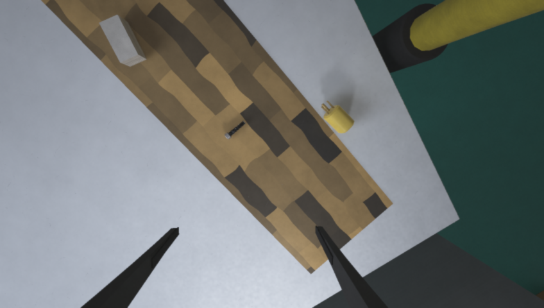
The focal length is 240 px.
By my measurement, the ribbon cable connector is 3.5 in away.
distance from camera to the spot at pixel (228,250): 17.5 in
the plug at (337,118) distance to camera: 15.1 in
